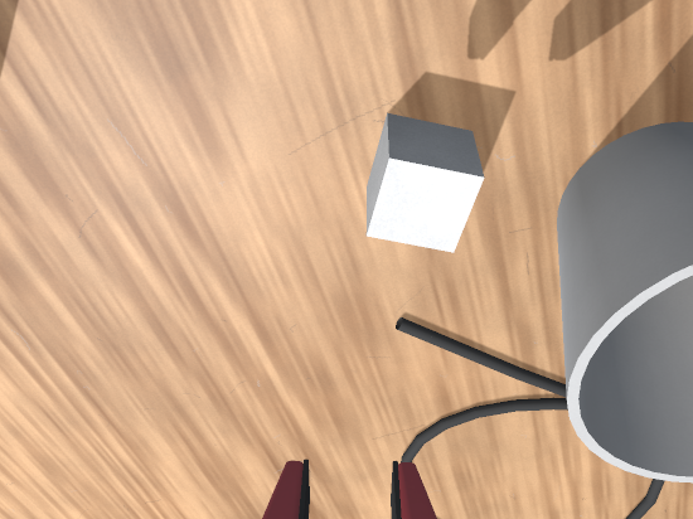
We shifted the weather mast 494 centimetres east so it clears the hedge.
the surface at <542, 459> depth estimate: 32 centimetres
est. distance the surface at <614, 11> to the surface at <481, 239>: 8 centimetres
